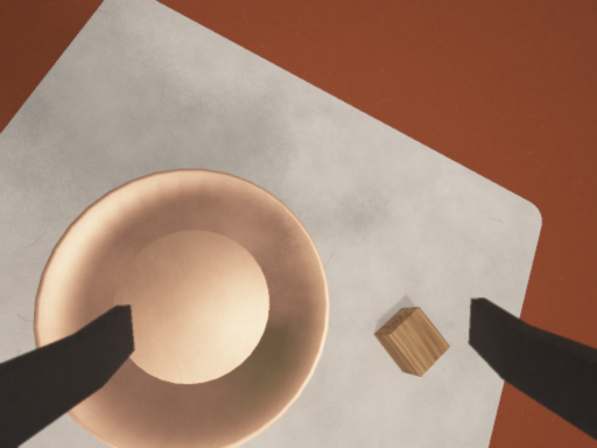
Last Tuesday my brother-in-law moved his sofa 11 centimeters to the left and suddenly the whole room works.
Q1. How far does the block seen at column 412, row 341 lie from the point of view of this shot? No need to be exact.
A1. around 27 centimeters

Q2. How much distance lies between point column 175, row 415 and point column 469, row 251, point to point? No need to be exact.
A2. around 25 centimeters

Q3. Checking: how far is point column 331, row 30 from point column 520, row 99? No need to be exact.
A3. around 19 centimeters

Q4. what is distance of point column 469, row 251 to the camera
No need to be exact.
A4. around 33 centimeters

